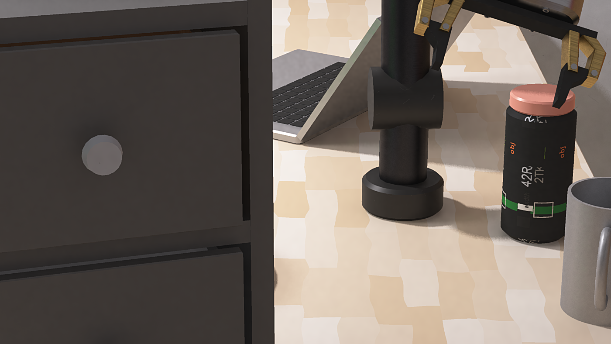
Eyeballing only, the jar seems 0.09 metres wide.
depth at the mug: 1.31 metres
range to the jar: 1.47 metres
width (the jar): 0.07 metres
